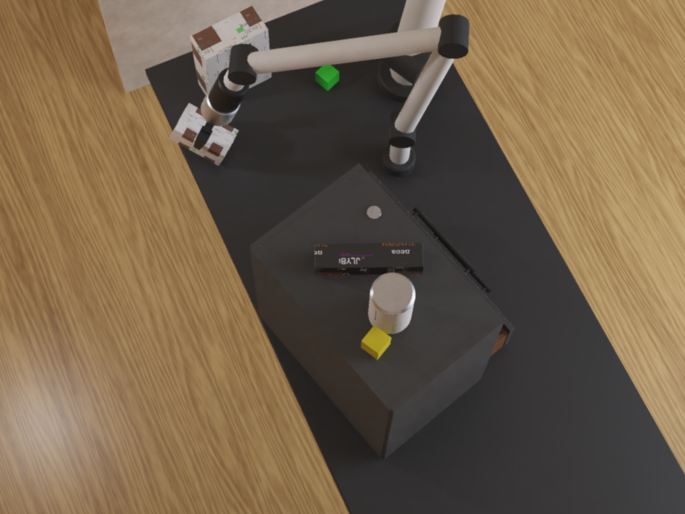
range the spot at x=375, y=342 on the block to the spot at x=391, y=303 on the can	0.09 meters
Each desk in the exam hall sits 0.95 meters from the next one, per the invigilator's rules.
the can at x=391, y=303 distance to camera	2.12 meters
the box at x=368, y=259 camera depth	2.22 meters
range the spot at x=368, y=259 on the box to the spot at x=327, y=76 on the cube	0.67 meters
